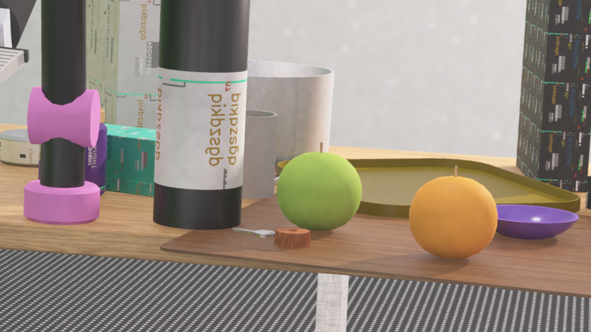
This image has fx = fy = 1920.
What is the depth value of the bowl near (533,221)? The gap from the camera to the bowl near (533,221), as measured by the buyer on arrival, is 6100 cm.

That 6100 cm doesn't fit this picture. I'd estimate 197 cm.

